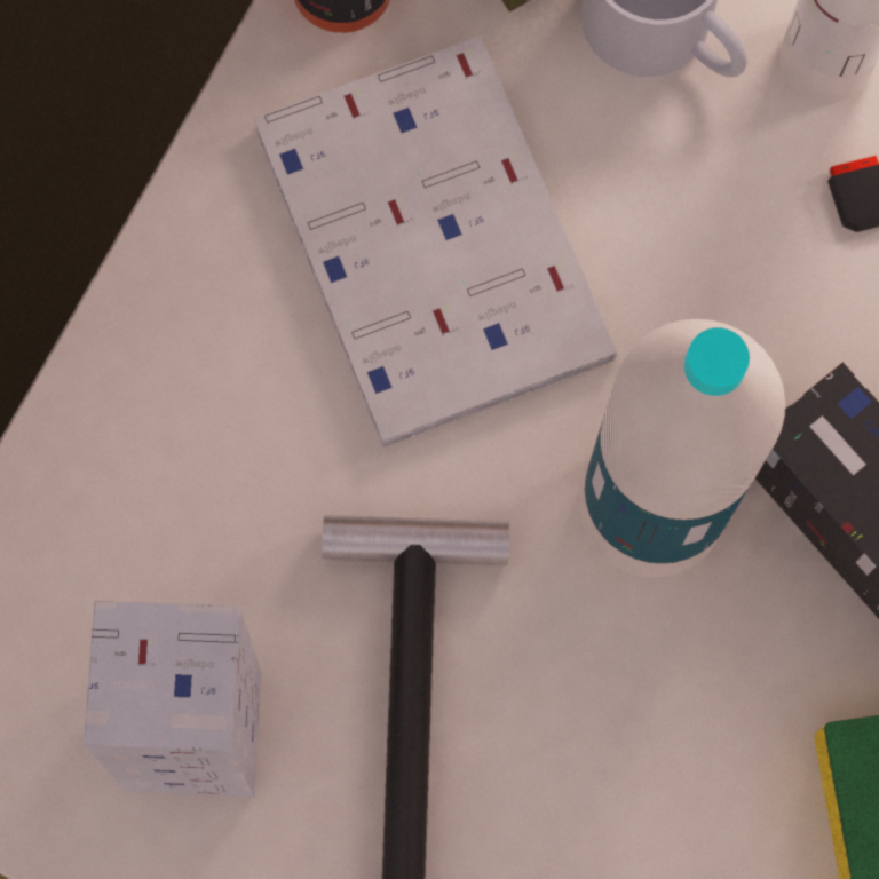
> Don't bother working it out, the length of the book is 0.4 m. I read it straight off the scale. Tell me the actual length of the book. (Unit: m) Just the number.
0.4
